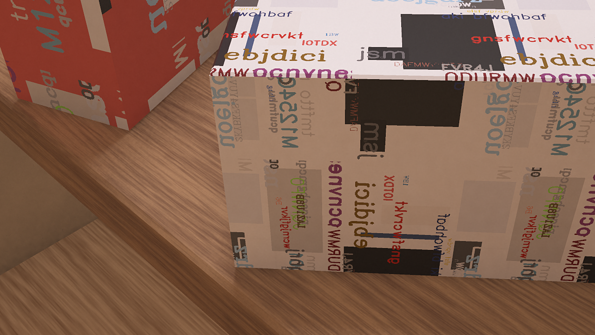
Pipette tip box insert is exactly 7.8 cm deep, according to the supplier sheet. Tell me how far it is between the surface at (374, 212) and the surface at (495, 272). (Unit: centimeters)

5 cm

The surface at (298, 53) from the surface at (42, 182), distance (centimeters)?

99 cm

